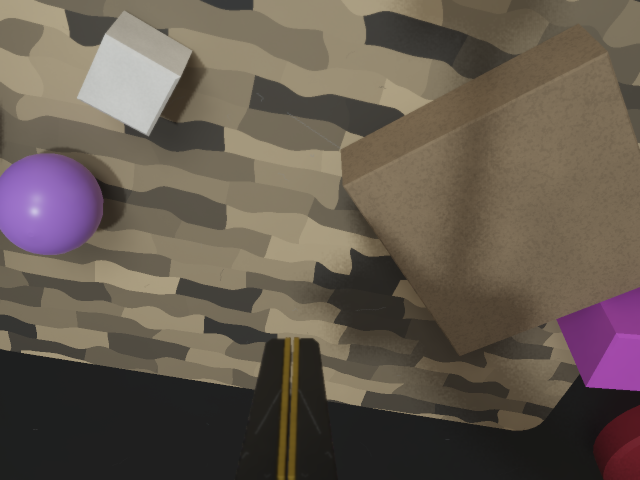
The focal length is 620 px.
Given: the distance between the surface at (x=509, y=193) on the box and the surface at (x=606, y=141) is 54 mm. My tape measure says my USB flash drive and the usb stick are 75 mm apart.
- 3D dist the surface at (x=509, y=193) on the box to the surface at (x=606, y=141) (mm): 54
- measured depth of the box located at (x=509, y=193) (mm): 334
